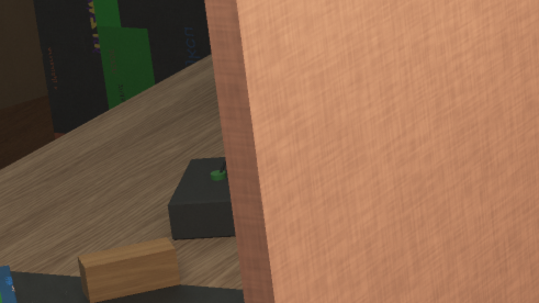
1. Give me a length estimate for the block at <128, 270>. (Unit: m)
0.08 m
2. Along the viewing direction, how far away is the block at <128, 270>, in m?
2.18 m
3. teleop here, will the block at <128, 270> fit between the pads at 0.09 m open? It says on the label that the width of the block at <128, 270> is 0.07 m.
yes
